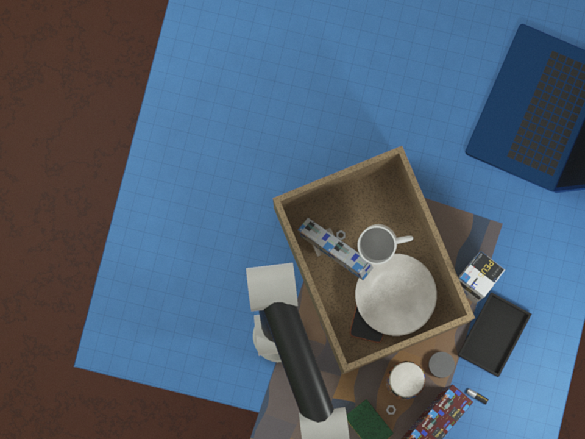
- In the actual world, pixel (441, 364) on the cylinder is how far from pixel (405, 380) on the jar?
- 0.14 meters
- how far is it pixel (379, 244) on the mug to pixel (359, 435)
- 0.42 meters
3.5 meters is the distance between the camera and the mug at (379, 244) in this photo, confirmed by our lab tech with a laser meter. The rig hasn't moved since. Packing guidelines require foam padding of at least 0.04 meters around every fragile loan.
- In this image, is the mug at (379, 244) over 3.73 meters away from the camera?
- no
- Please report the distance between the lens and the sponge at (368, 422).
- 3.52 meters
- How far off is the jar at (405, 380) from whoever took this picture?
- 3.45 meters
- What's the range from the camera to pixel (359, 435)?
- 3.52 meters
